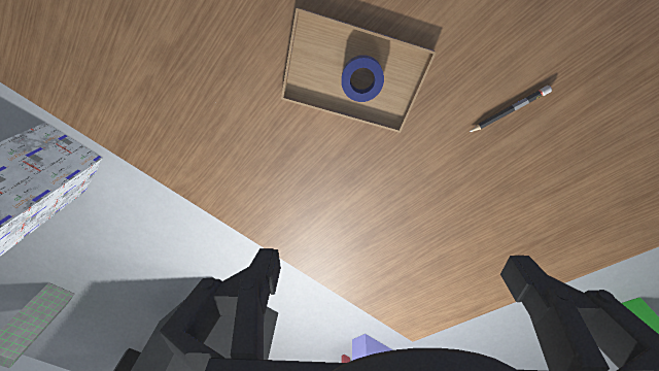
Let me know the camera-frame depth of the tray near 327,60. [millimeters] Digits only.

363

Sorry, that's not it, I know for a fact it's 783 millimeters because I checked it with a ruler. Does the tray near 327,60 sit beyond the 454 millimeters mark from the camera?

Yes.

